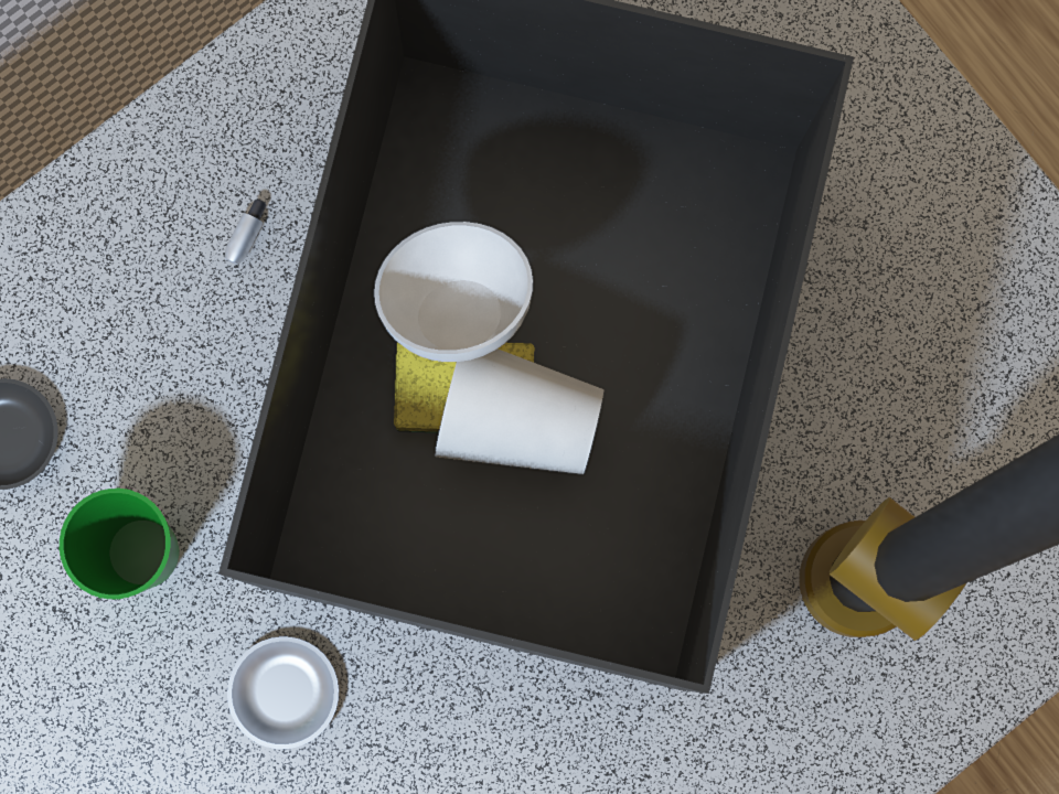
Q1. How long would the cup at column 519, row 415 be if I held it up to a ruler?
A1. 0.1 m

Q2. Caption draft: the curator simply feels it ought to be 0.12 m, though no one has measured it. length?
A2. 0.1 m

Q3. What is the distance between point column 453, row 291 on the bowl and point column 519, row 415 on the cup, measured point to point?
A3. 0.1 m

